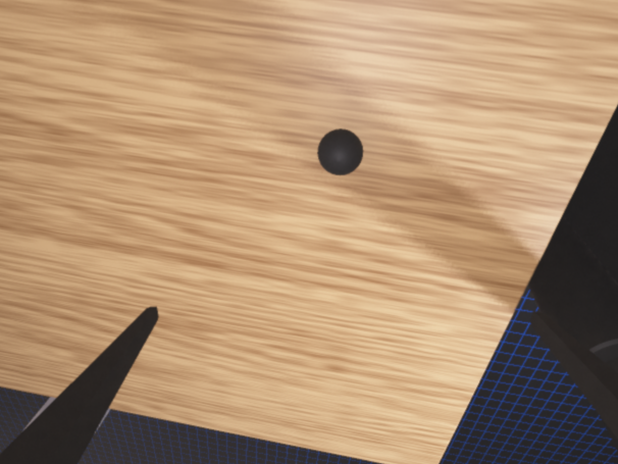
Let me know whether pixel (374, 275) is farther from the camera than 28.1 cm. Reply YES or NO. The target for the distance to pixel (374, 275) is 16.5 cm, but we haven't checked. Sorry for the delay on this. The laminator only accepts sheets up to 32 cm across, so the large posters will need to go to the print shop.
YES
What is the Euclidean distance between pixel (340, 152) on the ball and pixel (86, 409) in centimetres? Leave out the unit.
25.8
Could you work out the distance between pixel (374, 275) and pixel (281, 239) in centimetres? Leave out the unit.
10.2
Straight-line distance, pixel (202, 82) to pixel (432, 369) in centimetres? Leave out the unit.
39.2
